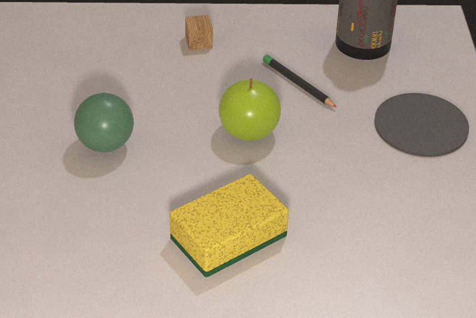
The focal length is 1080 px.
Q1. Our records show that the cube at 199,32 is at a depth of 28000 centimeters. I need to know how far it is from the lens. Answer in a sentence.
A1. About 116 centimeters, going by the photo. Is 28000 centimeters a typo?

